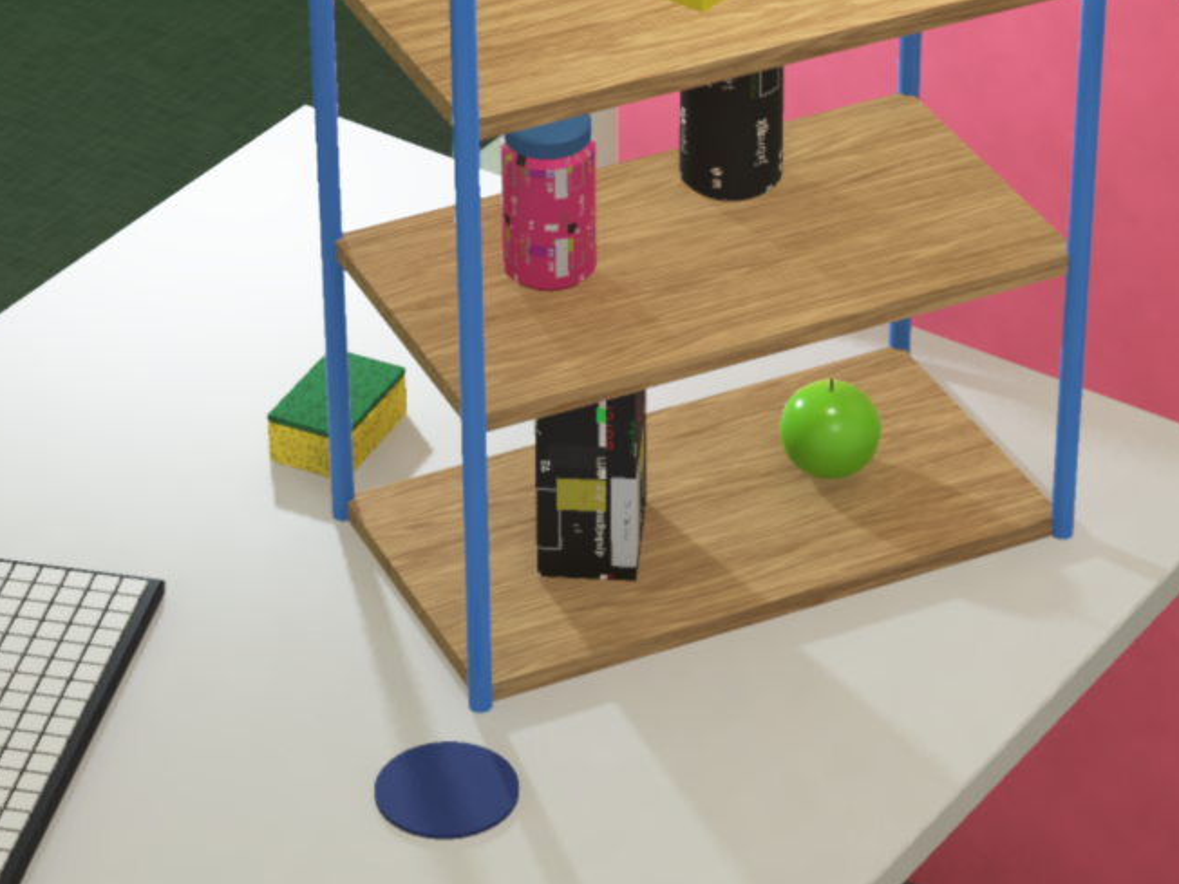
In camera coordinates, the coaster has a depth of 2.78 m.
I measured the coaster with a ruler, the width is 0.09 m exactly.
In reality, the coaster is 0.09 m wide.
